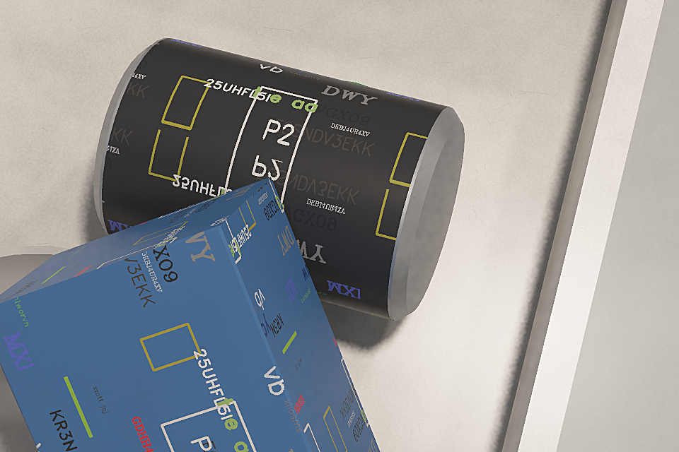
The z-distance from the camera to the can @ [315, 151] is 19.5 inches.
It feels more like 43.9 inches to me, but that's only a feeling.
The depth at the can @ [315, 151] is 19.5 inches.
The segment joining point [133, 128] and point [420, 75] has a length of 5.4 inches.
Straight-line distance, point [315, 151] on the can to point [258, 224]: 1.7 inches.
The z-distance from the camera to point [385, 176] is 19.3 inches.
